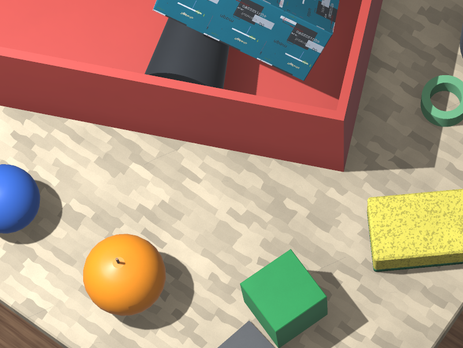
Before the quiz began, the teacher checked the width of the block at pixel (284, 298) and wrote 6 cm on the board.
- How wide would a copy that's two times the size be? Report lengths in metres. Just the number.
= 0.12
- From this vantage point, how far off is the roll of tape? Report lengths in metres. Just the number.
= 1.23
